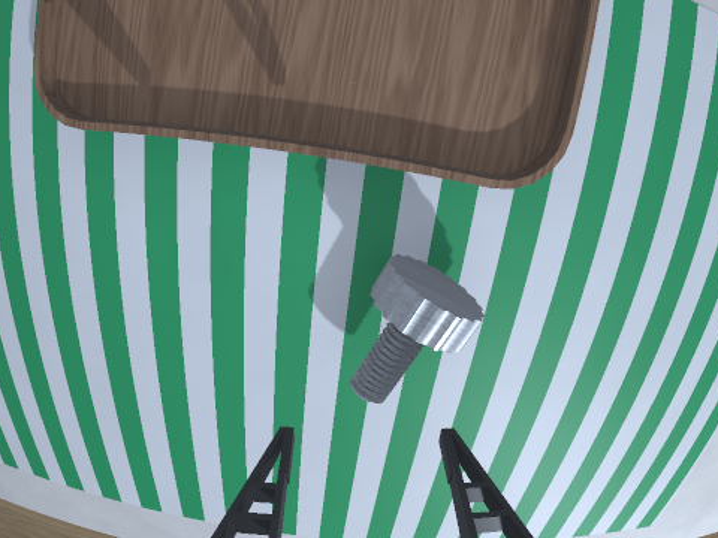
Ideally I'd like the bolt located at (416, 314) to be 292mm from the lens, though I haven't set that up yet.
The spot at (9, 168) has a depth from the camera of 196mm.
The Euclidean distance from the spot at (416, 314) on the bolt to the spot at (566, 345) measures 113mm.
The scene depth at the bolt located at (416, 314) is 176mm.
